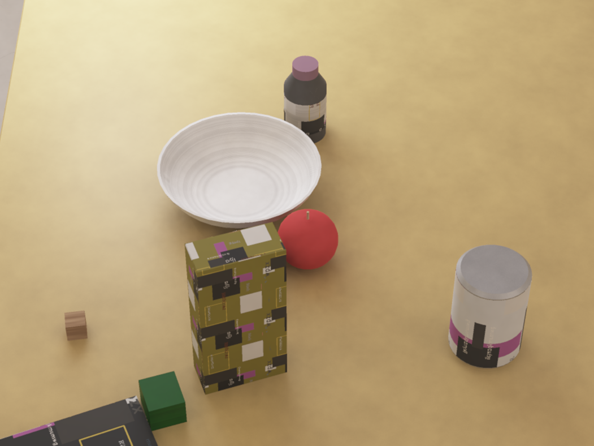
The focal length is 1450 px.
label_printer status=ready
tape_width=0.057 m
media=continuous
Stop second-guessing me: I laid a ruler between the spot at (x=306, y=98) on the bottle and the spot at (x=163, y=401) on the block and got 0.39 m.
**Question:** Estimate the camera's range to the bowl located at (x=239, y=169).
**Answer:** 1.51 m.

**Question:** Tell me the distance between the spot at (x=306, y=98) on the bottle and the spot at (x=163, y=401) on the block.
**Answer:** It's 0.39 m, as stated.

